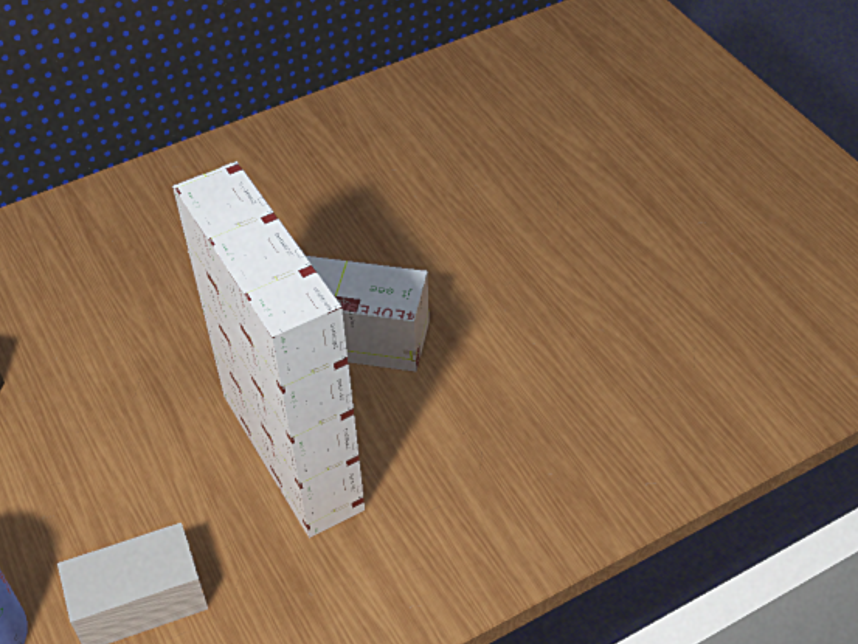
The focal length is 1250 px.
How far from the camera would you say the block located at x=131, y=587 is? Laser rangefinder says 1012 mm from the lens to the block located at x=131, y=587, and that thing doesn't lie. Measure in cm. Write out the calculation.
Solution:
Distance = 101.2 cm (your figure)
So the depth is 101.2 cm.
